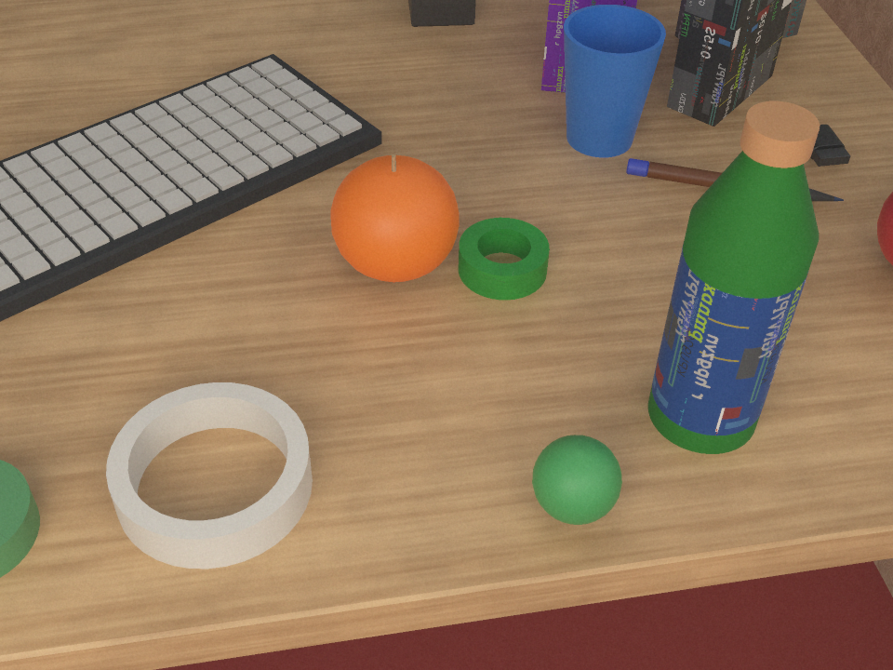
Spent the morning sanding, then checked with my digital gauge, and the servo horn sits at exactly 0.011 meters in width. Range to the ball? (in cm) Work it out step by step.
Physical span ≈ 4.1 cm
Edges: (545, 510), (608, 448)
Apparent span = sqrt((608 - 545)^2 + (510 - 448)^2) = 88 px
Focal length ≈ 1090 px
Distance = focal length * physical span / apparent span = 1090 * 4.1 / 88 = 50.8 cm
